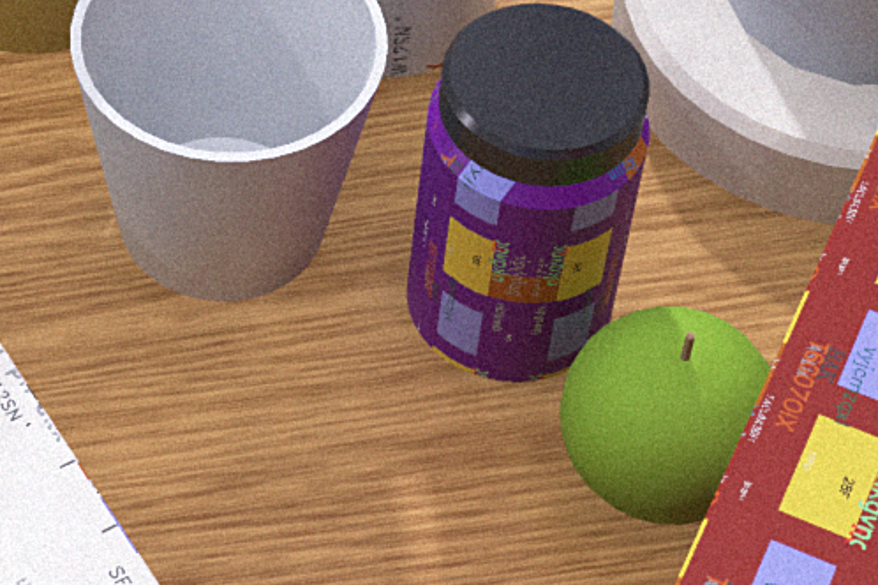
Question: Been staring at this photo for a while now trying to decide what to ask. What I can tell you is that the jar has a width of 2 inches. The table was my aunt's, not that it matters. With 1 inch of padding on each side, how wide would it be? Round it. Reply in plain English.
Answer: That comes to 4 inches.

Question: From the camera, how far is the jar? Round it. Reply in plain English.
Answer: The camera is 26 inches from the jar.

